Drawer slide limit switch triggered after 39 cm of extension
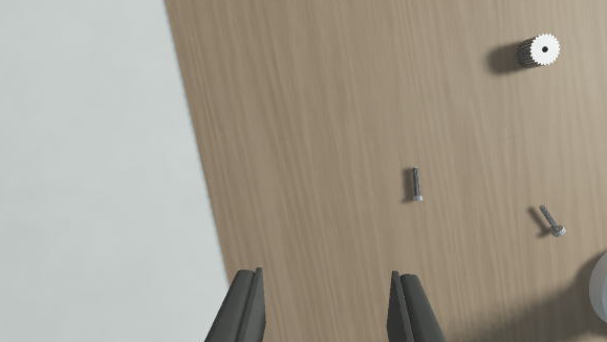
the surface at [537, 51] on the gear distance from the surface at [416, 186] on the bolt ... 14.9 cm
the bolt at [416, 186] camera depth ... 36.5 cm
